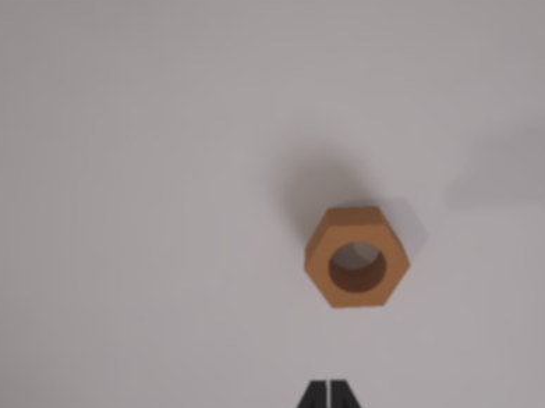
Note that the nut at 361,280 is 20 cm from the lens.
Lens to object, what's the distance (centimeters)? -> 20 cm
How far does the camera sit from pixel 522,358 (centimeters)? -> 22.1 cm
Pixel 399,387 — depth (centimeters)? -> 23.2 cm
